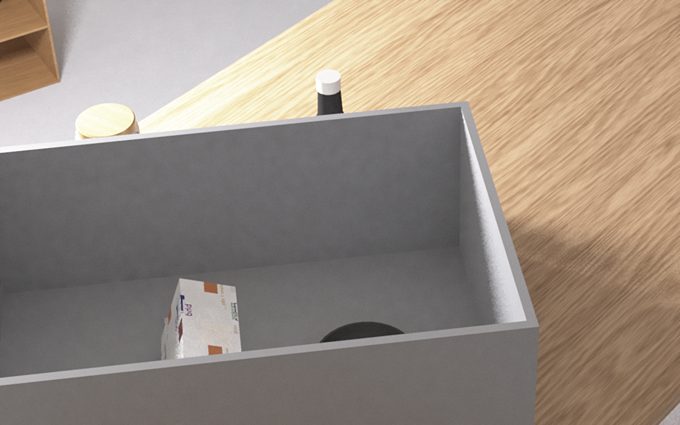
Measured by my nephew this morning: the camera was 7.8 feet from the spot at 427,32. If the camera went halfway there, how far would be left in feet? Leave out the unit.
3.9

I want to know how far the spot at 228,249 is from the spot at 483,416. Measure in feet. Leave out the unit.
1.5

